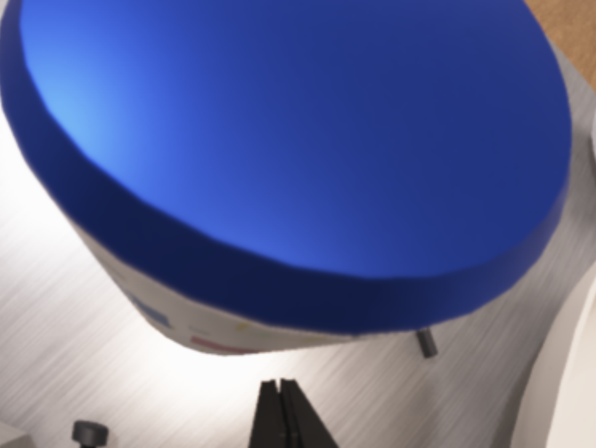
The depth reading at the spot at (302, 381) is 5.3 inches.
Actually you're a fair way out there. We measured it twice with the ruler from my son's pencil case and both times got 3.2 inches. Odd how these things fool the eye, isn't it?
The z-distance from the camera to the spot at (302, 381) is 3.2 inches.
